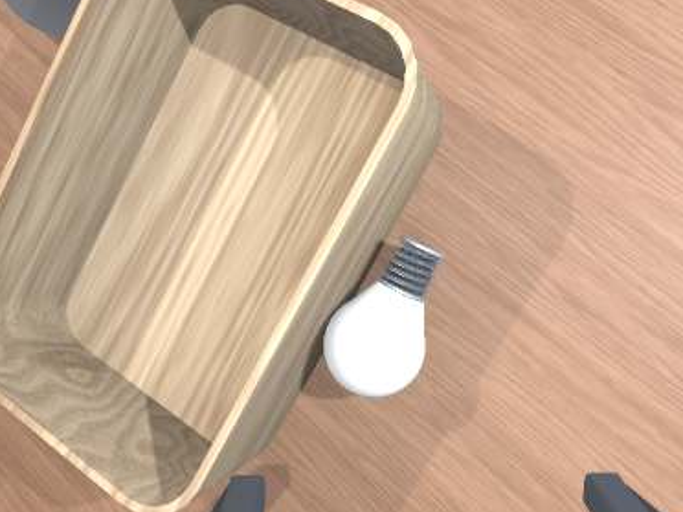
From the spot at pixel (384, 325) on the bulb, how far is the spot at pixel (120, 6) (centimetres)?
21.2 centimeters
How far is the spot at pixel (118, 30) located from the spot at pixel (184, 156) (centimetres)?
8.1 centimeters
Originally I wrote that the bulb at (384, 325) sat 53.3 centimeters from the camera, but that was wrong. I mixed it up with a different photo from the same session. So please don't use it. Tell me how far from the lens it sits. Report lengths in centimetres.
27.2 centimeters
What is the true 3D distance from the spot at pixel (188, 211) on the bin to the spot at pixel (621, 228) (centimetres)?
24.6 centimeters
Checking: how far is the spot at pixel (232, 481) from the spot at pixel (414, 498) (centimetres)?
18.9 centimeters
